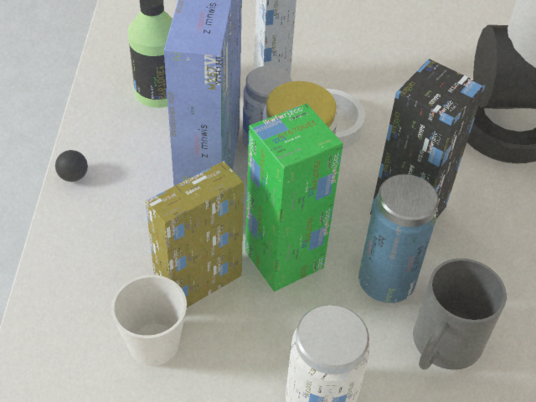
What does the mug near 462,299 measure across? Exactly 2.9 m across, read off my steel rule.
Roughly 2.9 inches. The 2.9 m figure must have the wrong number or unit.
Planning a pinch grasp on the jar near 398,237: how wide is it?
~2.5 inches
